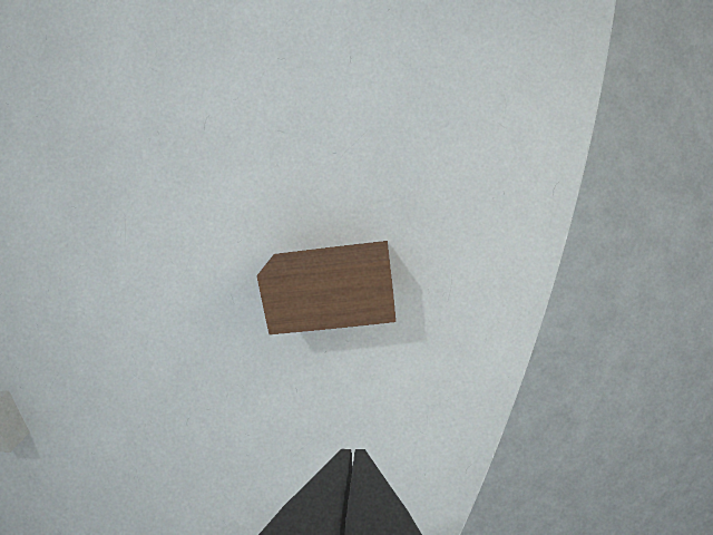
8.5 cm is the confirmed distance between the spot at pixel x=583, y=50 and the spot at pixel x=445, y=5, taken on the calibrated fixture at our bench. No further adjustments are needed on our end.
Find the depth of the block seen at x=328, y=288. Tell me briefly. 23.5 cm.
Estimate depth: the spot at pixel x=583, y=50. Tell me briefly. That's 23.1 cm.
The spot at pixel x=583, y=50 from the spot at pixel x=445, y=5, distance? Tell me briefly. It comes to 8.5 cm.
